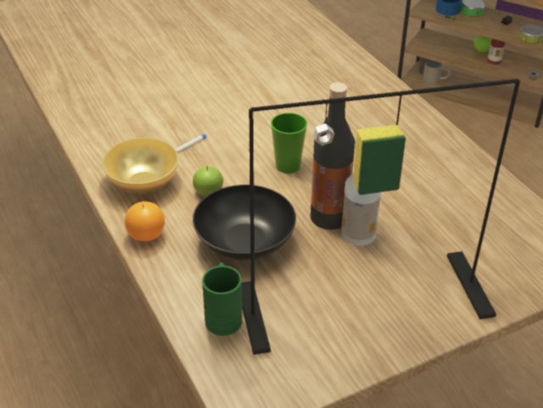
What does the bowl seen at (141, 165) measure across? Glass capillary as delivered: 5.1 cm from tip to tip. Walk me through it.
Depth ≈ 170.4 cm
Edge pixels: (103, 165), (176, 165)
Size in pixels = 176 - 103 = 73 px
Focal length ≈ 830 px
Real size = depth * size in pixels / focal length = 170.4 * 73 / 830 = 15.0 cm
